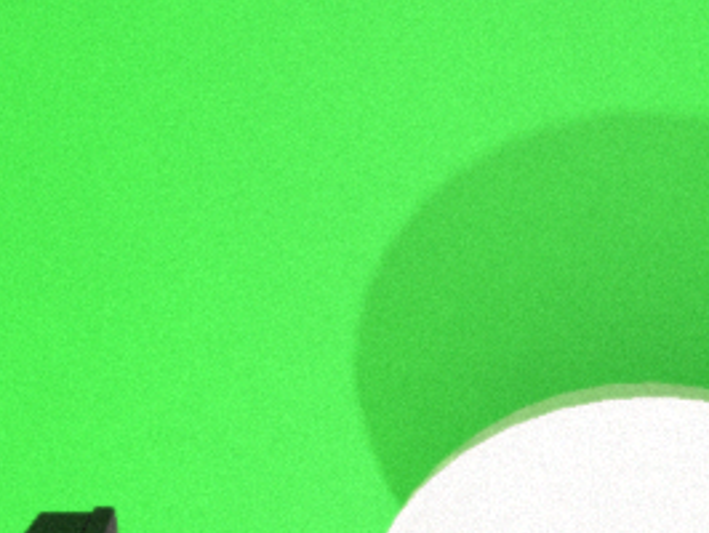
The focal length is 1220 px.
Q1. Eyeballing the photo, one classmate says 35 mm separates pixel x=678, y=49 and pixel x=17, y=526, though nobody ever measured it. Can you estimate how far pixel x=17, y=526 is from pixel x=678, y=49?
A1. 231 mm

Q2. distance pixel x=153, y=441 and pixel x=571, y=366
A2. 118 mm

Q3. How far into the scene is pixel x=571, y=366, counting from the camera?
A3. 328 mm

